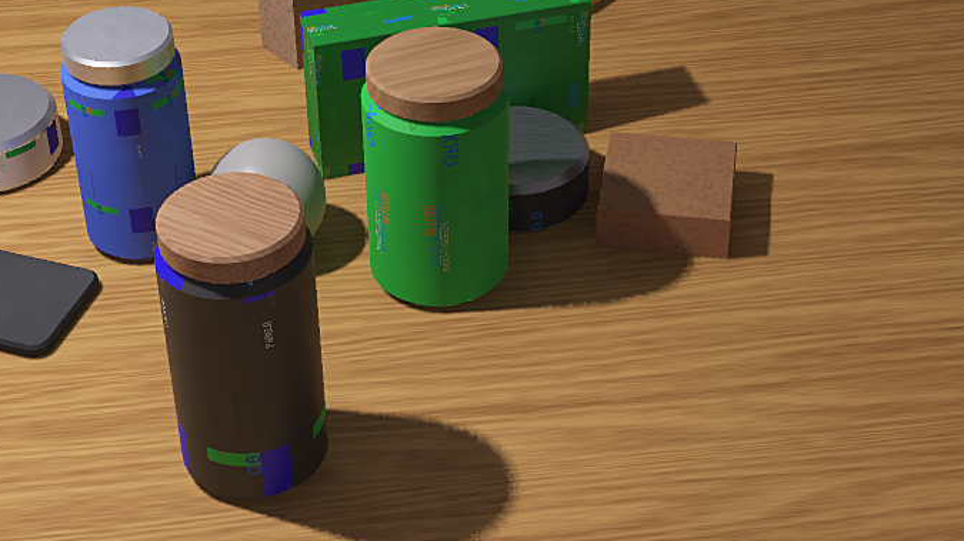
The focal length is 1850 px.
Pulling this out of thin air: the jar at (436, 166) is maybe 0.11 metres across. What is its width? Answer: I'd put it at 0.074 metres.
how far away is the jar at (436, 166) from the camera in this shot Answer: About 0.932 metres.
